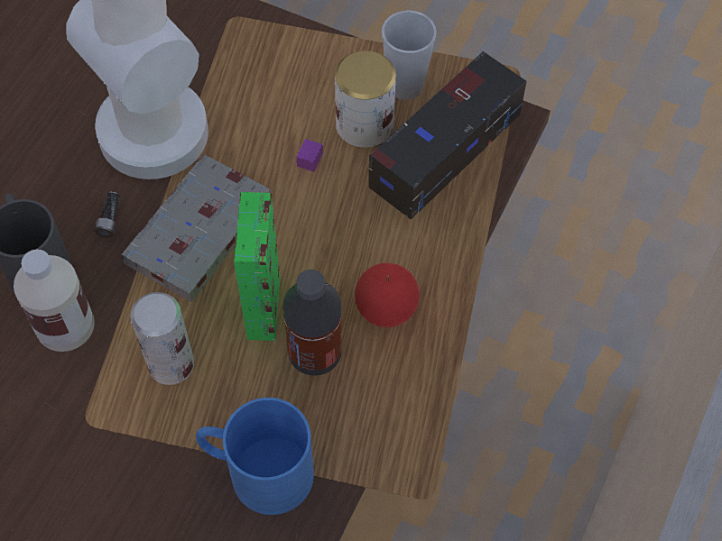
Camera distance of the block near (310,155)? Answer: 1.51 m
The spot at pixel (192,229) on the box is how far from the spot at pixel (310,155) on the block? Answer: 0.18 m
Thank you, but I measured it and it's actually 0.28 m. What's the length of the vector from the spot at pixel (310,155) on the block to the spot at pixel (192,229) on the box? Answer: 0.28 m
